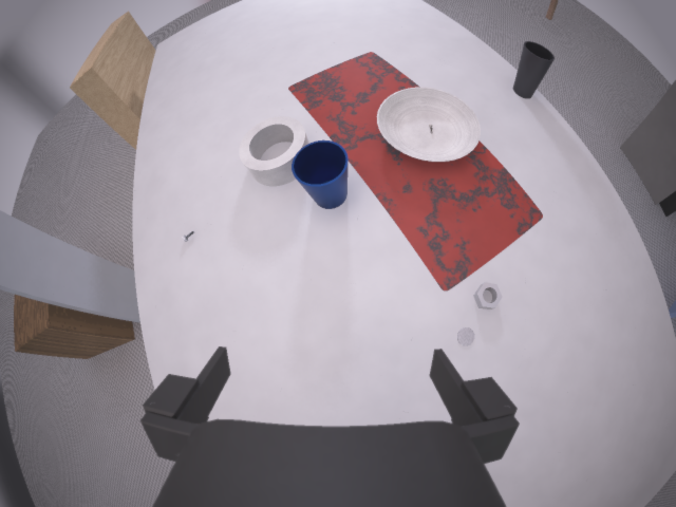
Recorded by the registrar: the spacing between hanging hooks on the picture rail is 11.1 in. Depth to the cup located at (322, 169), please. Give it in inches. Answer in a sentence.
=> The camera sees the cup located at (322, 169) at a depth of 15.9 in.
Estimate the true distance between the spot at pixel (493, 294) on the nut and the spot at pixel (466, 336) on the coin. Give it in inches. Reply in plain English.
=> Straight-line distance, the spot at pixel (493, 294) on the nut to the spot at pixel (466, 336) on the coin: 2.7 in.
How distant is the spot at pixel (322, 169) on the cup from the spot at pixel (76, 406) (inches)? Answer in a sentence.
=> Going straight from the spot at pixel (322, 169) on the cup to the spot at pixel (76, 406) covers 87.3 in.
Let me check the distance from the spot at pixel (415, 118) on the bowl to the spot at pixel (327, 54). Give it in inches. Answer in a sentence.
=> Measured in 3D, the distance from the spot at pixel (415, 118) on the bowl to the spot at pixel (327, 54) is 11.7 in.
